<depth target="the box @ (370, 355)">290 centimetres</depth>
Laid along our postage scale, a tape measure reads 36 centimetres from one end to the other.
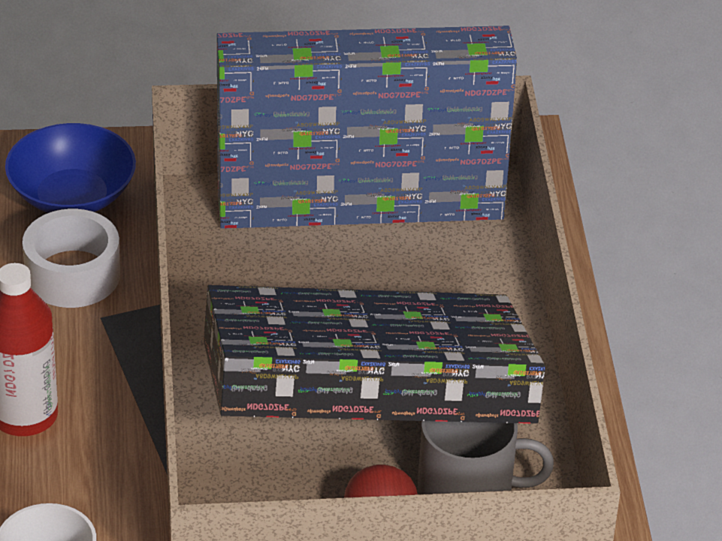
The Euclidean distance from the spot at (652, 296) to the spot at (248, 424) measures 161 centimetres.
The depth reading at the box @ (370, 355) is 290 centimetres.
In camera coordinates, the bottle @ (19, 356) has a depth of 301 centimetres.
